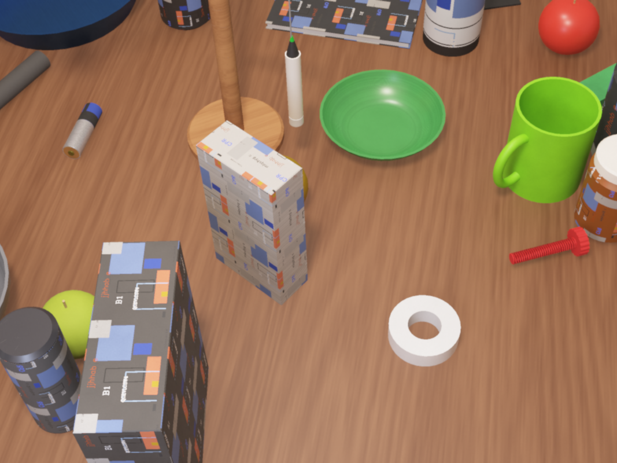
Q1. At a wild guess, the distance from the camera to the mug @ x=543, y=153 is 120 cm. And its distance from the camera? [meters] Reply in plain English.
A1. Depth: 0.92 metres.

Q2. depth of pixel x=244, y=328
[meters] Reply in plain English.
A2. It's 0.892 metres away.

